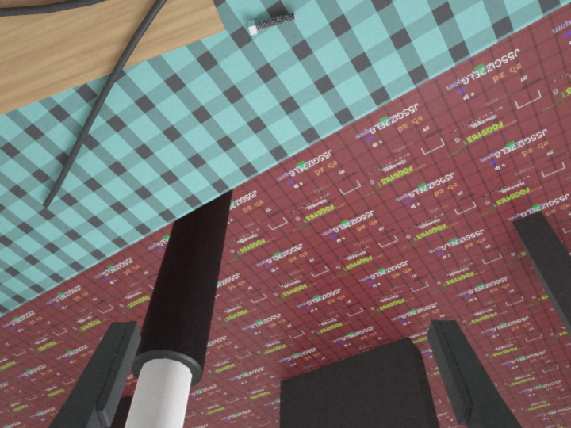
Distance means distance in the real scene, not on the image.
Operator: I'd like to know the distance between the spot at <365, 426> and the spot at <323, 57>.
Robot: about 163.9 centimetres
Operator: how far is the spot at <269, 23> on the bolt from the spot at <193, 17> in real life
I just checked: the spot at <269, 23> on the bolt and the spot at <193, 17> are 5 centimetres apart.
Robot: 5 centimetres
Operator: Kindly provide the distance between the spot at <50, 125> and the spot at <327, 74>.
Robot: about 21.5 centimetres
